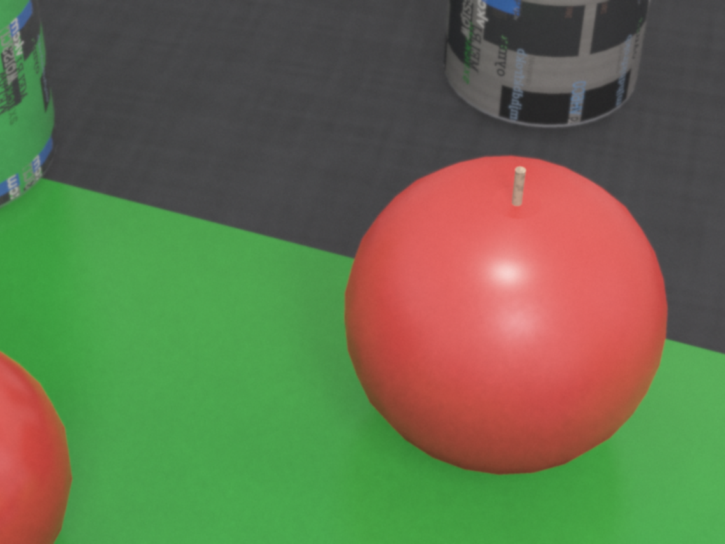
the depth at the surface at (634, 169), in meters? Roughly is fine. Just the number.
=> 0.51
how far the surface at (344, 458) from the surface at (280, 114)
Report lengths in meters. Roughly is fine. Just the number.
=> 0.15
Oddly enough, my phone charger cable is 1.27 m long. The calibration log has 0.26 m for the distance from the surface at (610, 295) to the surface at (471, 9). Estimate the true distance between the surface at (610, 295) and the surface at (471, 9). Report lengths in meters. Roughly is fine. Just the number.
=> 0.26
